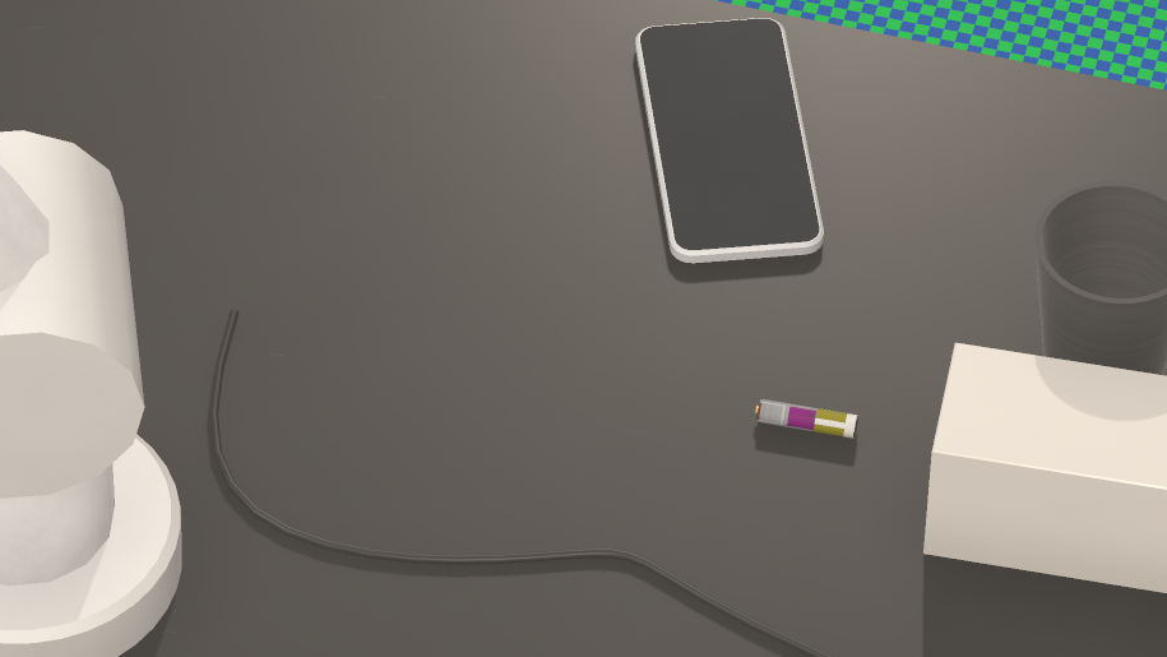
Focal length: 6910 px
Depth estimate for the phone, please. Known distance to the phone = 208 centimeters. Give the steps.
Depth ≈ 208.0 cm (given)
Answer: 208.0 cm
